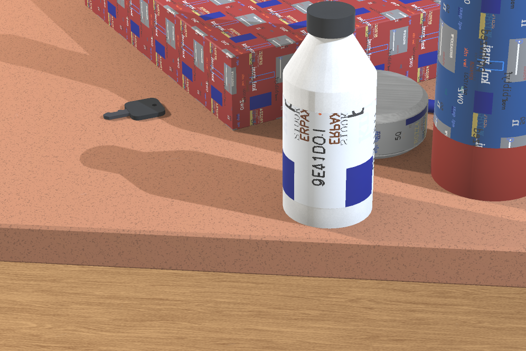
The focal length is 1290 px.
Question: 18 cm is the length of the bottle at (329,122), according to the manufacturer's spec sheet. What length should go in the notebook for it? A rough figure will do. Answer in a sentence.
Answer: The overall length of the bottle at (329,122) works out to 18 cm.

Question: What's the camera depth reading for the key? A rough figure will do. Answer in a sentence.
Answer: Measured from the camera, the key is 121 cm away.

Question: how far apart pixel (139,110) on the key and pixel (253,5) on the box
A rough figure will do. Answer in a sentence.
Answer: The Euclidean distance from pixel (139,110) on the key to pixel (253,5) on the box measures 16 cm.

